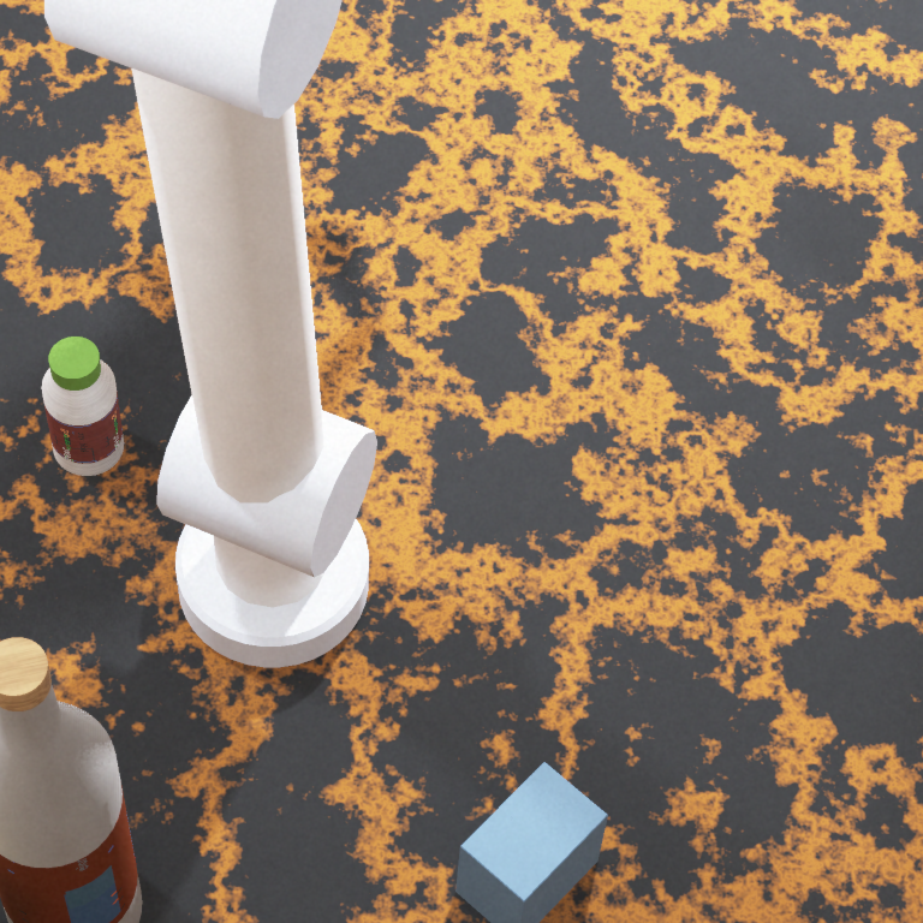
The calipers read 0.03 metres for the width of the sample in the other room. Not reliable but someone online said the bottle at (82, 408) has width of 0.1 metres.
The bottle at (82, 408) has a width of 0.04 metres.
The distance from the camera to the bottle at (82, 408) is 1.51 metres.
